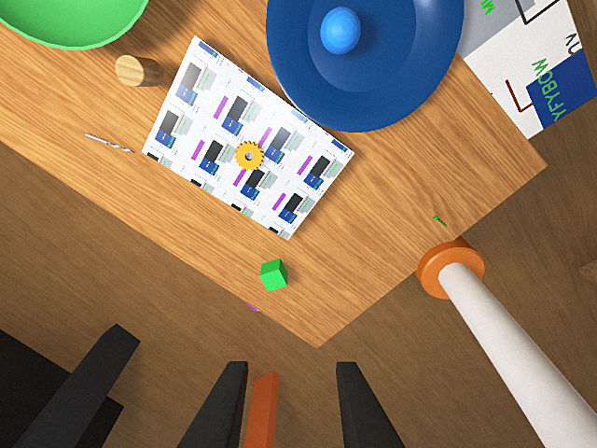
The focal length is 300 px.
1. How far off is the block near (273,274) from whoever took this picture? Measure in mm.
413 mm
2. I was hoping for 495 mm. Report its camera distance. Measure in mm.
413 mm
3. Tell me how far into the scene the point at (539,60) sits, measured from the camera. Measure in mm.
324 mm
